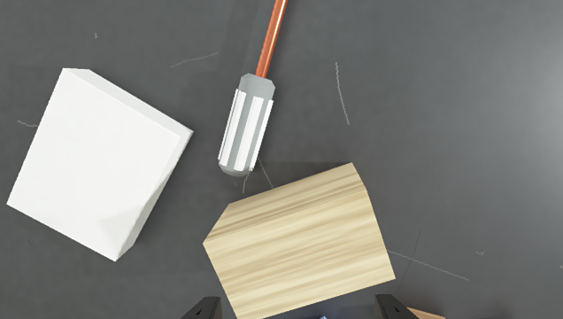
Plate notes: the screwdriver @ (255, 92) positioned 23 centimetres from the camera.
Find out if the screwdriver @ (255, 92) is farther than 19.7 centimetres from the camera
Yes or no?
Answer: yes
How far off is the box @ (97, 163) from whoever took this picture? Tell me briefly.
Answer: Depth: 24.6 centimetres.
